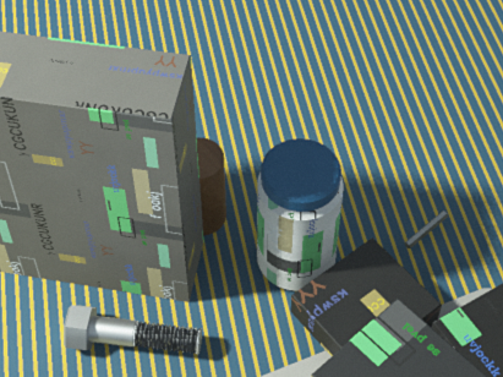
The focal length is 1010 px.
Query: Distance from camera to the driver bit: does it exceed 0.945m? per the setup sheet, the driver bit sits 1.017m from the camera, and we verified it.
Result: Yes
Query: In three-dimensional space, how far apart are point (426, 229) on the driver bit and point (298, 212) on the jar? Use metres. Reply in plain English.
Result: 0.195m
